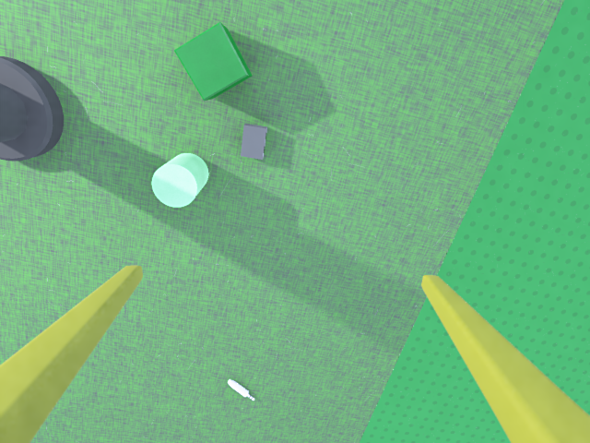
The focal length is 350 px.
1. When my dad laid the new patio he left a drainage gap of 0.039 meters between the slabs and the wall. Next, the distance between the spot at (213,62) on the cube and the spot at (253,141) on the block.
0.077 meters
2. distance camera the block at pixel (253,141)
0.328 meters
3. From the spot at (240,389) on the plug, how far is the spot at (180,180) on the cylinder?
0.294 meters
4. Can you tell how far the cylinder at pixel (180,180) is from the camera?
0.304 meters
